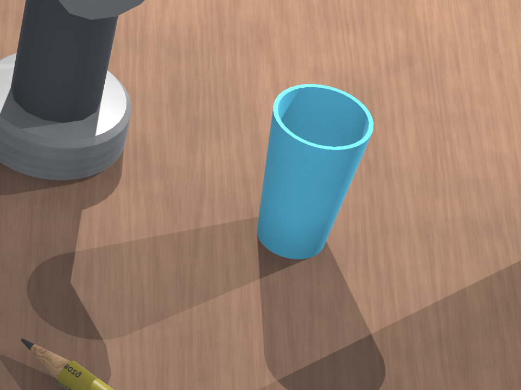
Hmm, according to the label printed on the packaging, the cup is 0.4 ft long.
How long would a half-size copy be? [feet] It works out to 0.2 ft.
